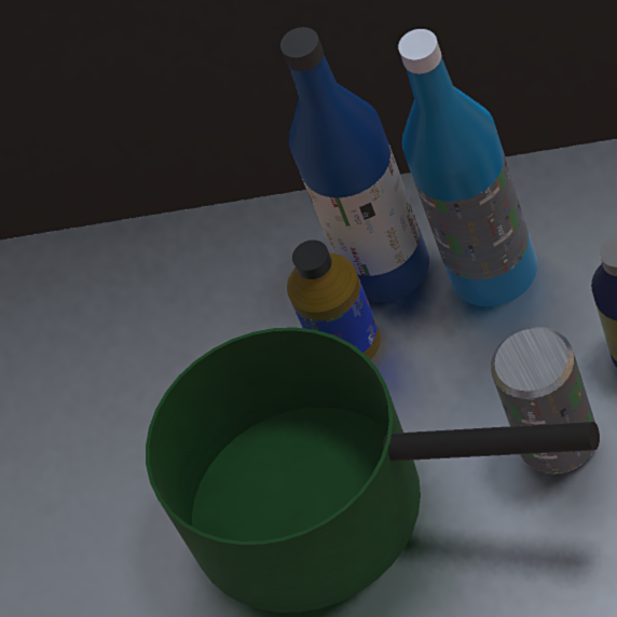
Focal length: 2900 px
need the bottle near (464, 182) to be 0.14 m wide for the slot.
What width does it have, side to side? Something like 0.07 m.
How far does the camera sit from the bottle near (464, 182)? I'd say 2.3 m.
